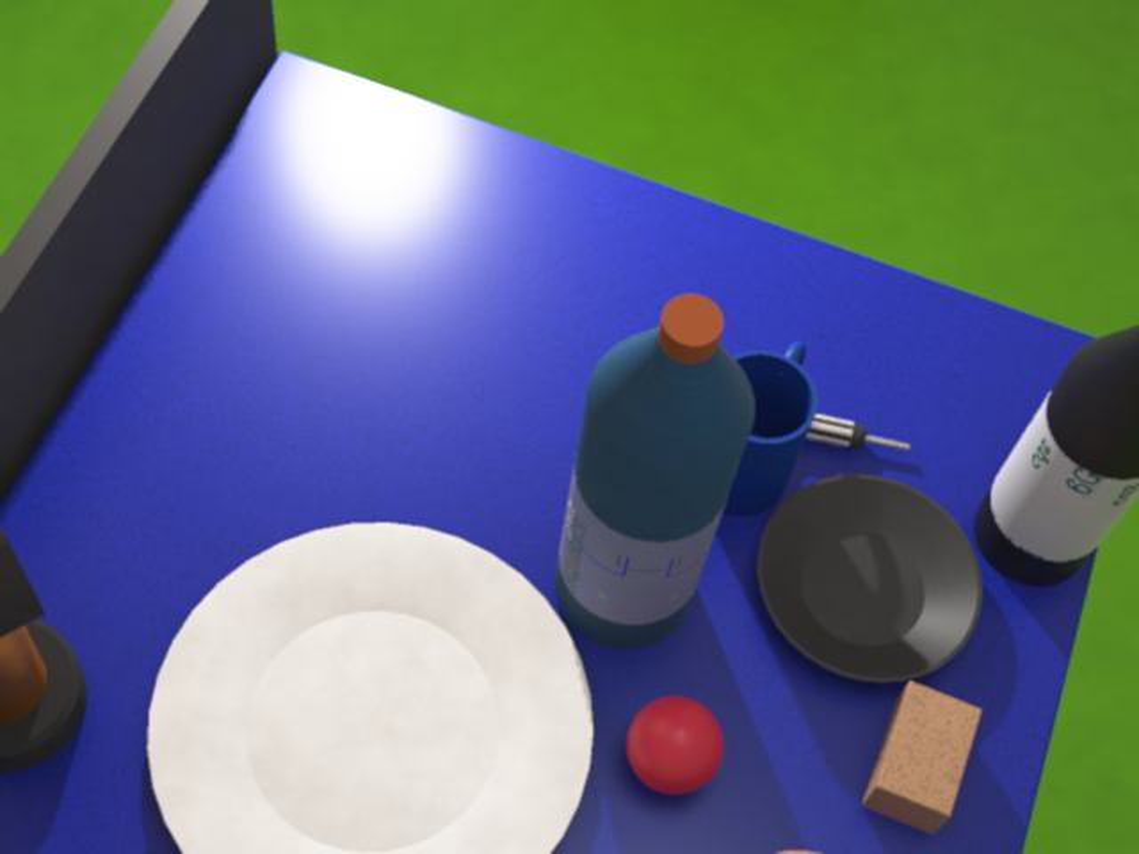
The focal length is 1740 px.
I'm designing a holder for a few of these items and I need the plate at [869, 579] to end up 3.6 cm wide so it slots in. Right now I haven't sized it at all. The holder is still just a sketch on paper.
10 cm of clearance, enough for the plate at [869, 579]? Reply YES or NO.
NO.
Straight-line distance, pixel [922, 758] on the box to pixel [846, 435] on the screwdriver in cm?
~23.2 cm.
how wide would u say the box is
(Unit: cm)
~5 cm.
